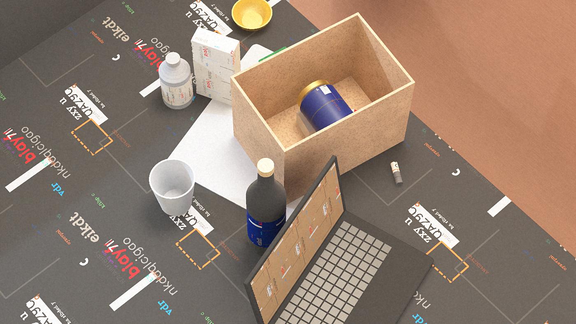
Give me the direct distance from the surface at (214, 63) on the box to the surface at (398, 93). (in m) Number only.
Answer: 0.39
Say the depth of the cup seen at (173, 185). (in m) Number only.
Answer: 2.29
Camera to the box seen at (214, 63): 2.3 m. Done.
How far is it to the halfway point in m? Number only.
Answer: 1.15
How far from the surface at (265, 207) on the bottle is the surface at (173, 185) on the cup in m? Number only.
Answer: 0.3
